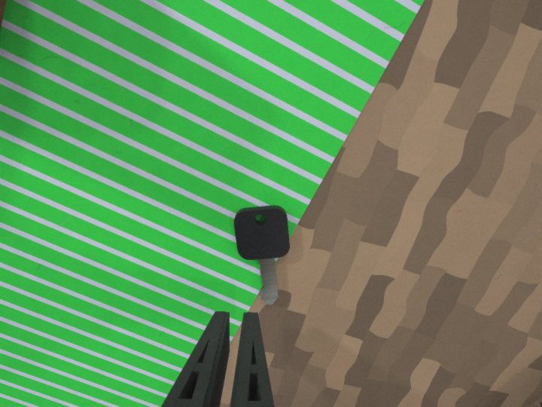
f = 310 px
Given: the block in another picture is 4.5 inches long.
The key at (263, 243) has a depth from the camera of 4.4 inches.
